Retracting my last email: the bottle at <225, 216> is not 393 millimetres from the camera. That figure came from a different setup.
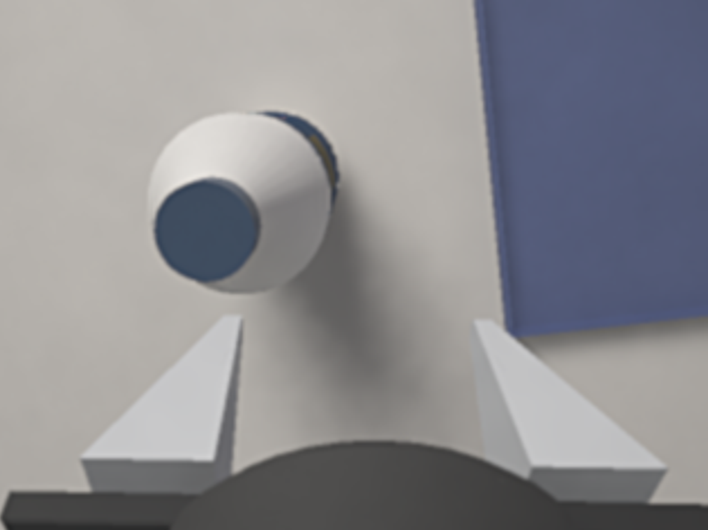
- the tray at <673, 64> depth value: 360 millimetres.
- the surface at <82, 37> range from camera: 362 millimetres.
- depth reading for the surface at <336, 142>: 373 millimetres.
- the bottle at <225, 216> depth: 200 millimetres.
